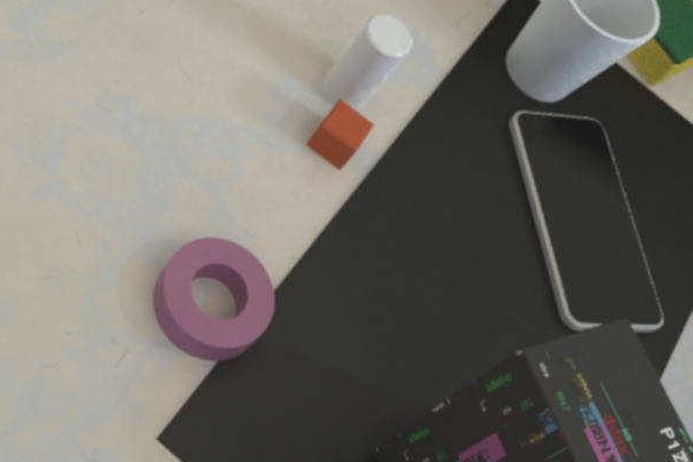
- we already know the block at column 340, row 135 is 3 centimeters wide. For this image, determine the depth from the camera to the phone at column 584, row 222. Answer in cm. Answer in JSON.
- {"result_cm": 91.7}
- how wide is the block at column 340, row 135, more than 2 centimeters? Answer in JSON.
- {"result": true}
